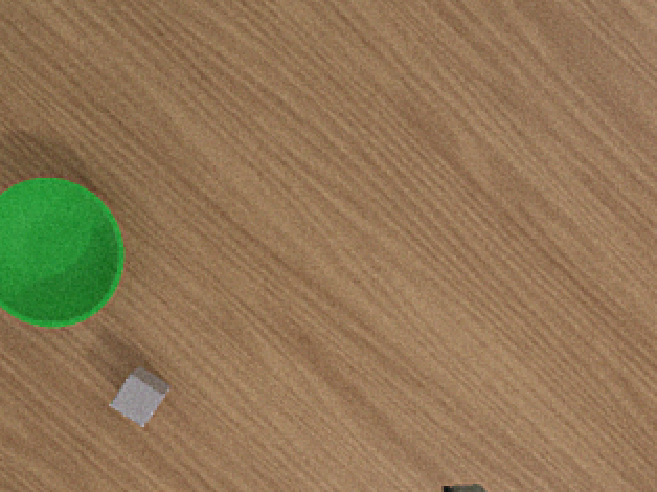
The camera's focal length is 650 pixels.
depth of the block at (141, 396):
34.1 cm.
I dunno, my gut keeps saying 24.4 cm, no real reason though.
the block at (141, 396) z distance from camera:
34.1 cm.
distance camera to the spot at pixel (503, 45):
37 cm.
